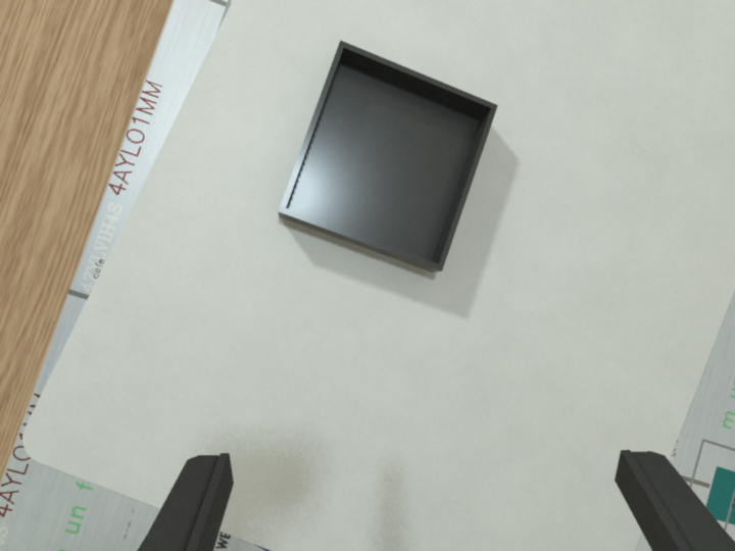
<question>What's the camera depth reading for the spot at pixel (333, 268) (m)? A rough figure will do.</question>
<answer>0.4 m</answer>
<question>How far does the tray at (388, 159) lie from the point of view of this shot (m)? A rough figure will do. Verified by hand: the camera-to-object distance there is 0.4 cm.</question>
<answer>About 0.4 m, going by the photo. Is 0.4 cm a typo?</answer>
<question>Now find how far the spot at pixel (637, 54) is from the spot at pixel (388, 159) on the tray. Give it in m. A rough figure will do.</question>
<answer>0.22 m</answer>
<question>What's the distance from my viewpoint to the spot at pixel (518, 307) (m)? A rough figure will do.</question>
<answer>0.42 m</answer>
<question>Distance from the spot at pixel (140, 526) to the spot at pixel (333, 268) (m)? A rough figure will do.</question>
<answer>0.21 m</answer>
